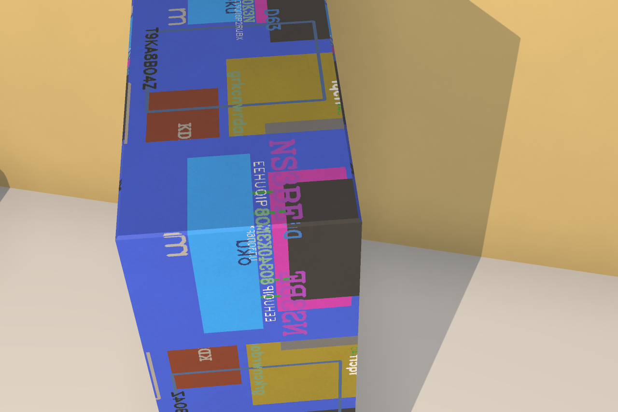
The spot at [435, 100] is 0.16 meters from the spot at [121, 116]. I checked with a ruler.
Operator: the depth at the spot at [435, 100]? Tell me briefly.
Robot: Depth: 0.436 meters.
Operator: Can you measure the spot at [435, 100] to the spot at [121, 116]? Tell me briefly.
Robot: Straight line: 0.16 meters.
